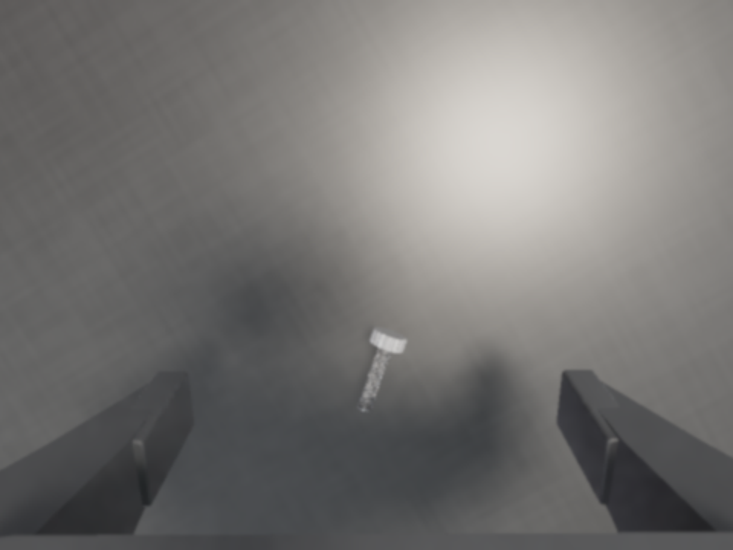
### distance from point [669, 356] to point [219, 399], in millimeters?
190 millimeters

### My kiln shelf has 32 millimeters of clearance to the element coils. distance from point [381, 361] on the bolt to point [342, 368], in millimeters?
20 millimeters

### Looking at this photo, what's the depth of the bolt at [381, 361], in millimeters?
231 millimeters

